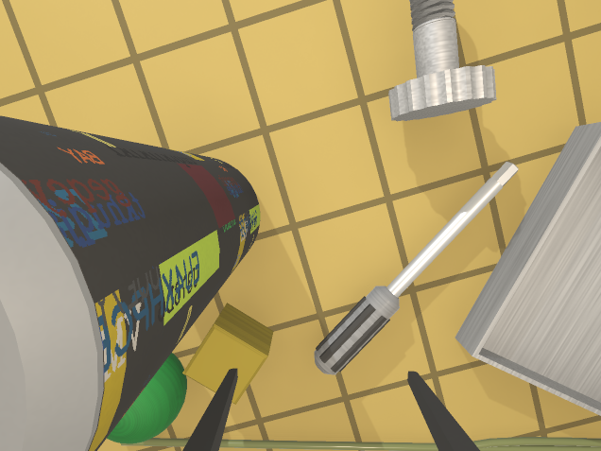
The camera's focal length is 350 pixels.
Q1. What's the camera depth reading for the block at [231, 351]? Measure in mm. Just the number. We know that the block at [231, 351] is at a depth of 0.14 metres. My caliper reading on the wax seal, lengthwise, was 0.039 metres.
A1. 140

